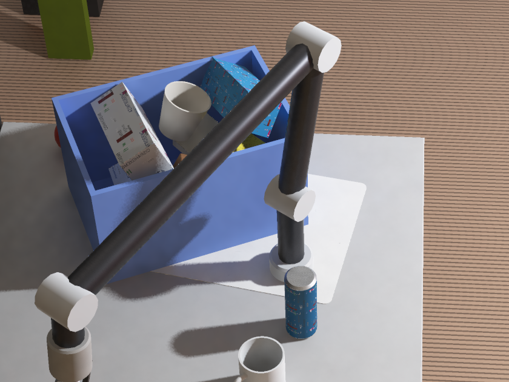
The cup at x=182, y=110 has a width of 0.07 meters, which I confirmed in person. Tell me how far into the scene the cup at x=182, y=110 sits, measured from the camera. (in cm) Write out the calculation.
Real span ~ 7.0 cm, as given
Opposite edges: (163, 98), (199, 123)
Span in pixels = sqrt((199 - 163)**2 + (123 - 98)**2) = 44 px
Focal length ~ 1380 px
Depth = focal length * real span / span in pixels = 1380 * 7.0 / 44 = 219.5 cm
